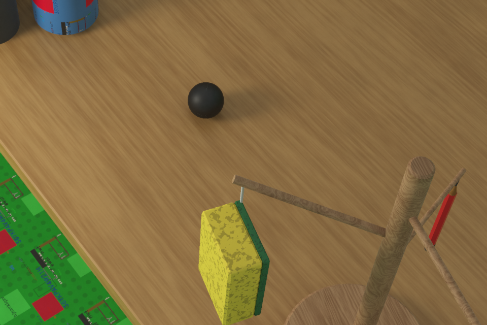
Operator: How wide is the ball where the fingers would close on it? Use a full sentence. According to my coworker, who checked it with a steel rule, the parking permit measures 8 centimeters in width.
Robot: The physical width of the ball comes out to 4.2 centimeters.
